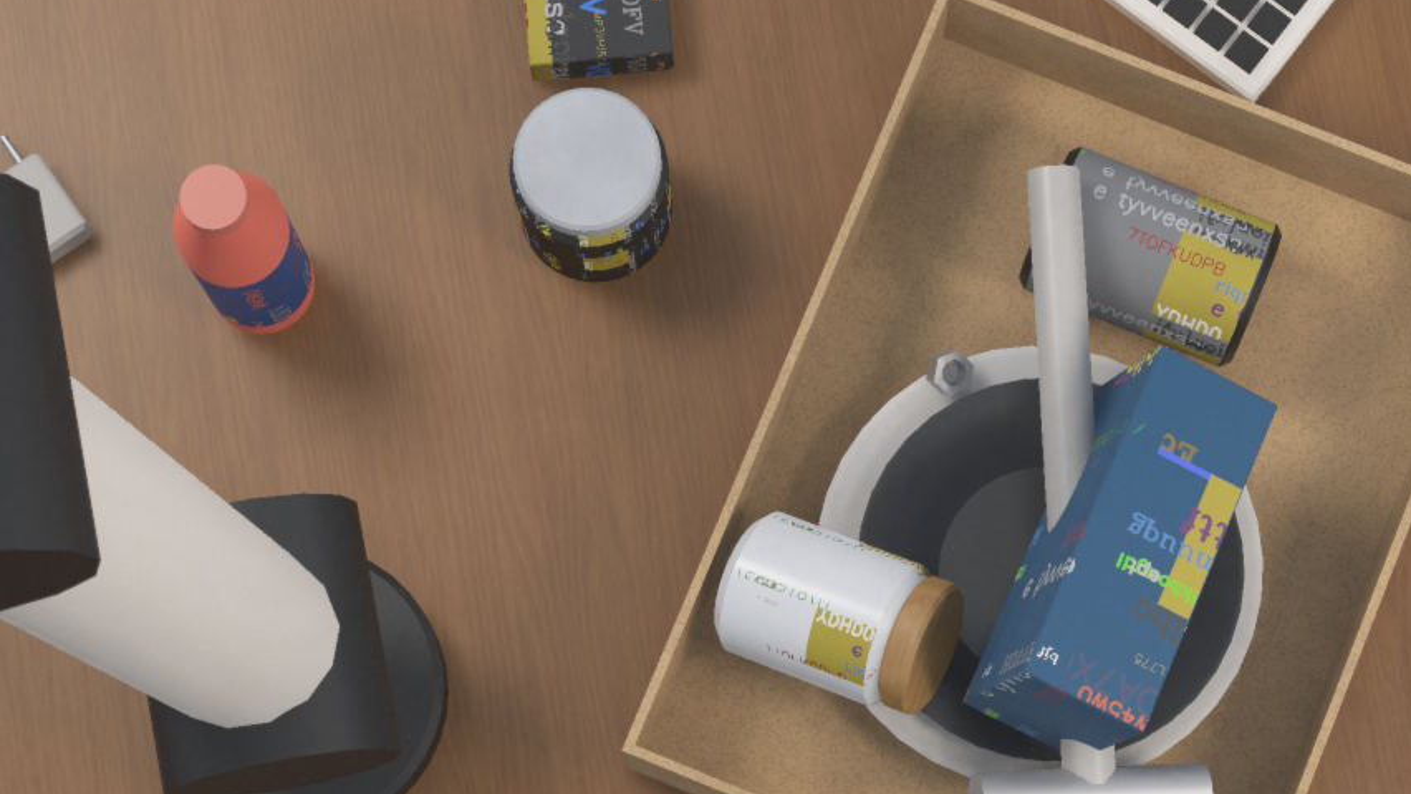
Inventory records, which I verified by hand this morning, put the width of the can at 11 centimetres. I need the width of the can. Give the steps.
Actual size ≈ 11.0 cm (given)
There's nothing to calculate: the width is 11.0 cm.
